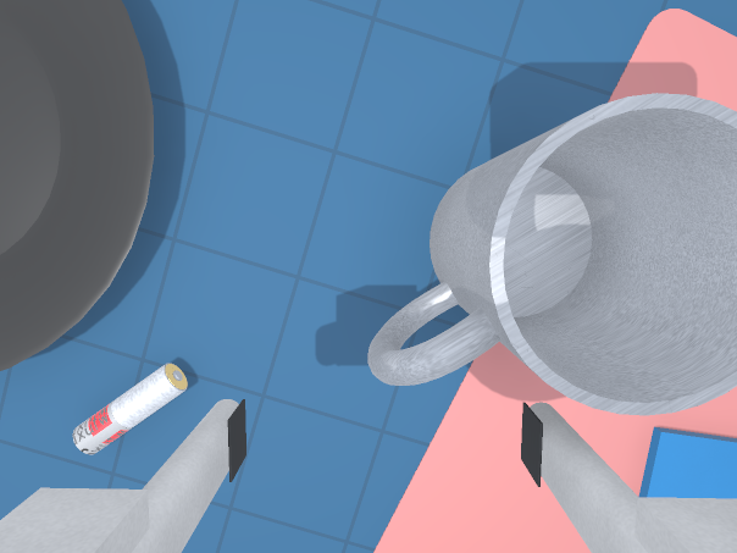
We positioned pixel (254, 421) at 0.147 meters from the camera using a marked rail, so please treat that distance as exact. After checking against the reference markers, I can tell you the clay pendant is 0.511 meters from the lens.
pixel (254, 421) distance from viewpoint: 0.147 meters.
